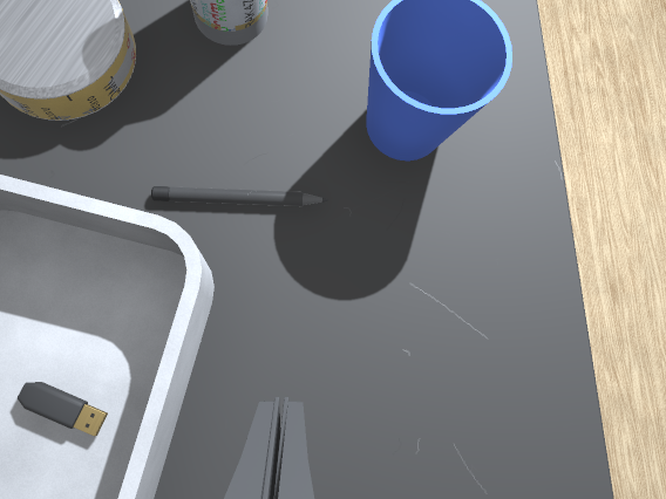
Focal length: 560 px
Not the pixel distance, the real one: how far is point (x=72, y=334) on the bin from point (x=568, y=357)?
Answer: Approximately 28 centimeters
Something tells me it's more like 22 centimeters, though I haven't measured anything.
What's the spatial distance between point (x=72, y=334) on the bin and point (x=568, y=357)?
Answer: Approximately 28 centimeters
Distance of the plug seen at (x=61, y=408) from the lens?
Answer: Approximately 28 centimeters
